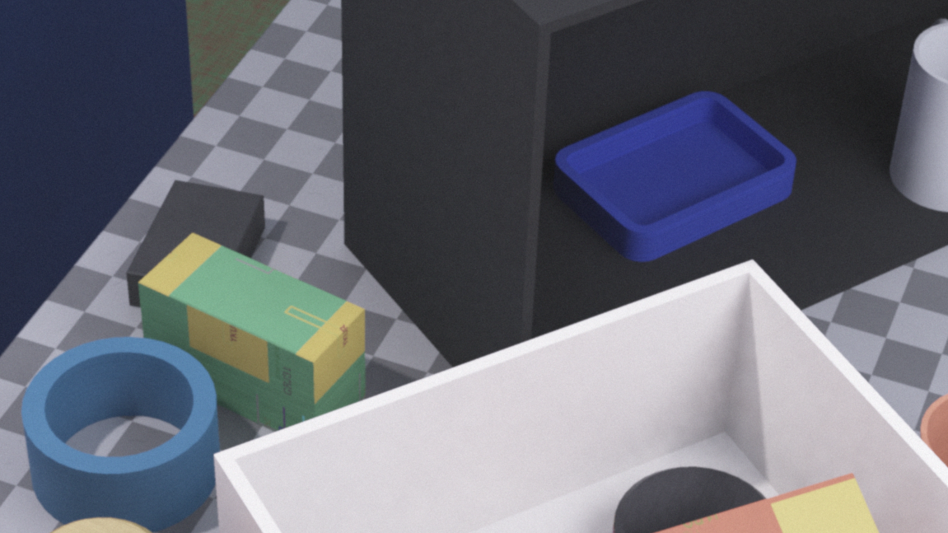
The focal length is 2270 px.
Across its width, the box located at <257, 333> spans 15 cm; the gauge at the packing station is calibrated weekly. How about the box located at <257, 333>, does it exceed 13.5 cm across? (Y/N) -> Y
